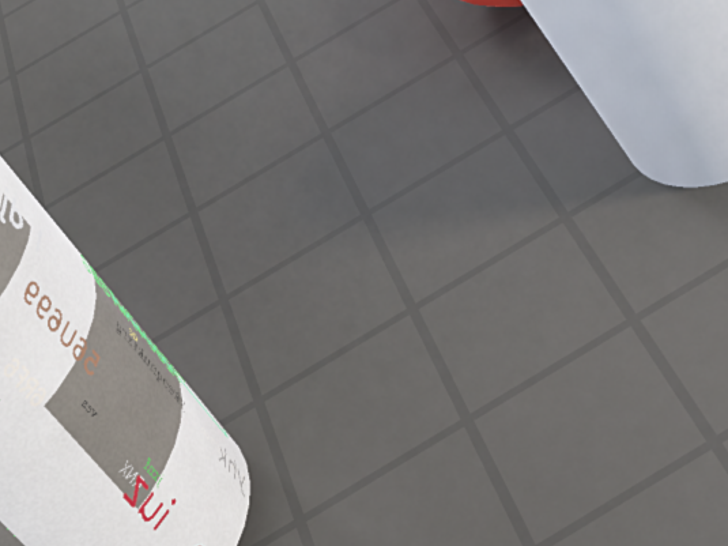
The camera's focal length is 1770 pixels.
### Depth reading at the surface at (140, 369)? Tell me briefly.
Approximately 355 millimeters.

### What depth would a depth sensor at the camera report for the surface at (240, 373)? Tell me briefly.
I'd estimate 422 millimeters.

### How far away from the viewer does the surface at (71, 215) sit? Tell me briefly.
Roughly 503 millimeters from the viewpoint.

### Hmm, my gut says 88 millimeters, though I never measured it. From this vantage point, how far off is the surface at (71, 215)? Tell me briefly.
Roughly 503 millimeters from the viewpoint.

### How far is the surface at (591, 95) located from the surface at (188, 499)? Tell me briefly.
Looks like 122 millimeters.

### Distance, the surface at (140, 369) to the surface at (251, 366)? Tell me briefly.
approx 69 millimeters

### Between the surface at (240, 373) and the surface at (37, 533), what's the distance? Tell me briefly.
Close to 90 millimeters.

